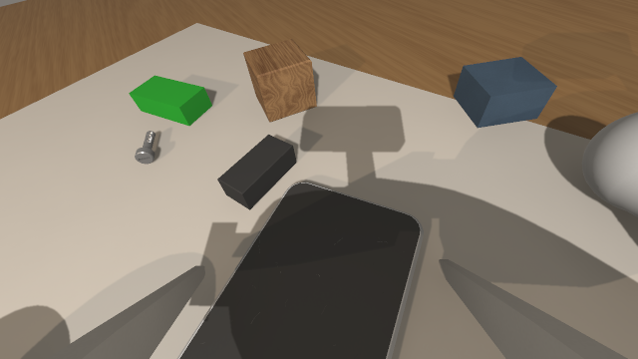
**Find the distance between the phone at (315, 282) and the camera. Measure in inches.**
5 inches

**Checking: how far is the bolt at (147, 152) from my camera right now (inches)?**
7.6 inches

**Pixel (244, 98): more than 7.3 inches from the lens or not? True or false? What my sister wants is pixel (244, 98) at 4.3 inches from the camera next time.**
true

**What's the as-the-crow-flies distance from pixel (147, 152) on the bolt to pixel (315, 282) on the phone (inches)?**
5.8 inches

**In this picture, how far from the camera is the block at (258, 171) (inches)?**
6.4 inches

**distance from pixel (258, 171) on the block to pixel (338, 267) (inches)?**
2.8 inches

